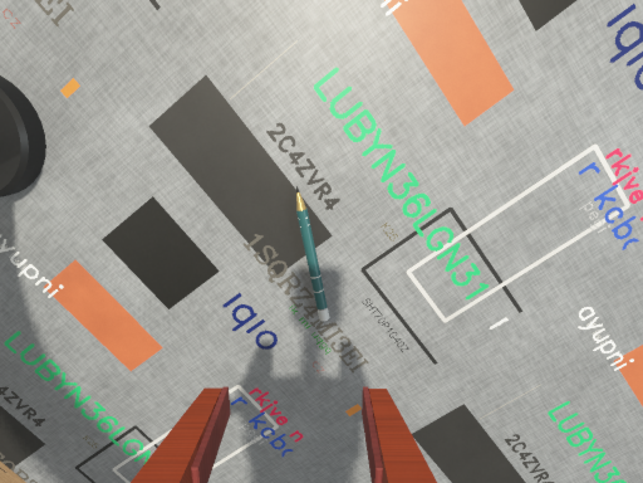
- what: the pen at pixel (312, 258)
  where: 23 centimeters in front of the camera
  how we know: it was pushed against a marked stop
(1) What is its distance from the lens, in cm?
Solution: 23
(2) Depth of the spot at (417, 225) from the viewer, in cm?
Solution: 22.9
